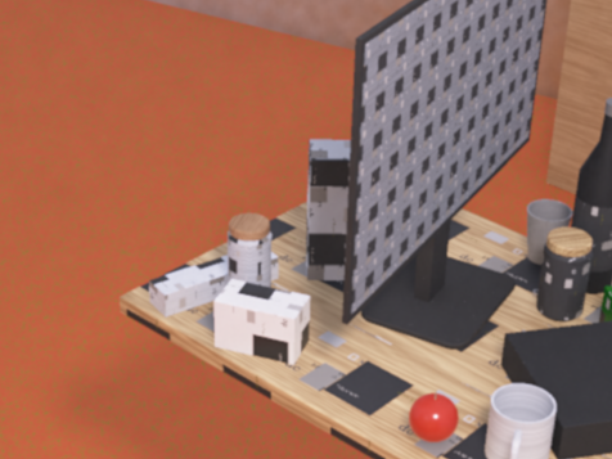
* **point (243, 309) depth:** 1.83 m.
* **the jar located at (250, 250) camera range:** 1.89 m.
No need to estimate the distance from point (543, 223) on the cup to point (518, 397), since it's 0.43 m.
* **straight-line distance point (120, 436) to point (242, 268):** 1.33 m.
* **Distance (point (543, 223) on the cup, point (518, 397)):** 0.43 m.
